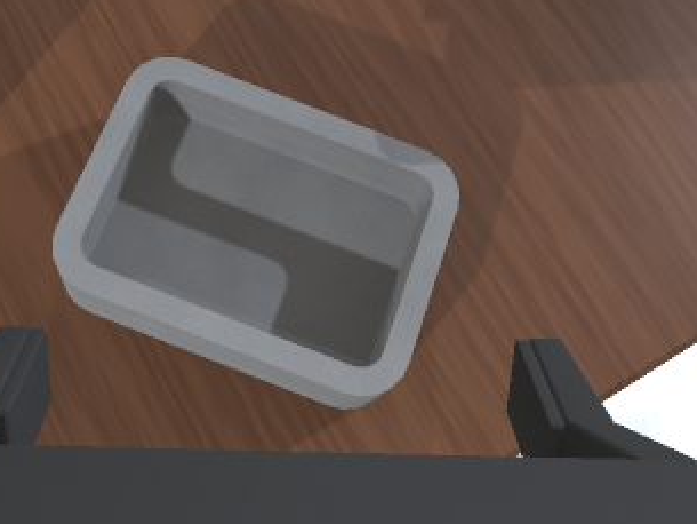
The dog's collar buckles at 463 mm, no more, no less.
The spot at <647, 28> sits 301 mm from the camera.
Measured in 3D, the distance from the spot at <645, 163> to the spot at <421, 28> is 76 mm.
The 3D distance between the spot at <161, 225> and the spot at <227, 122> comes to 33 mm.
